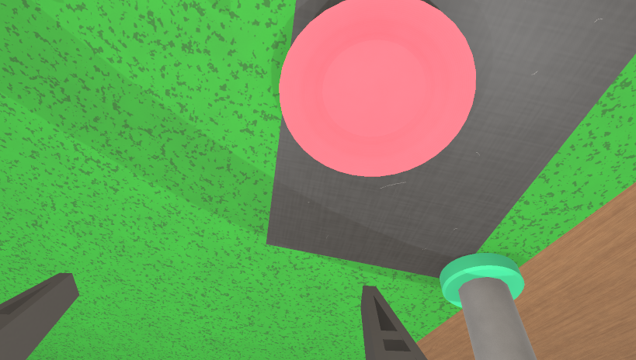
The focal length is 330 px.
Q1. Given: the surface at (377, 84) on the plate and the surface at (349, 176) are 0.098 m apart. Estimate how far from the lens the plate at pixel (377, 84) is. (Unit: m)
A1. 0.257

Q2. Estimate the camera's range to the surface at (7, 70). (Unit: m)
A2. 0.287

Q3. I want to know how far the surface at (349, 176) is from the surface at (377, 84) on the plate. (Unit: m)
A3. 0.098

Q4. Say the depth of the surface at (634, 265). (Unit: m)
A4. 1.407

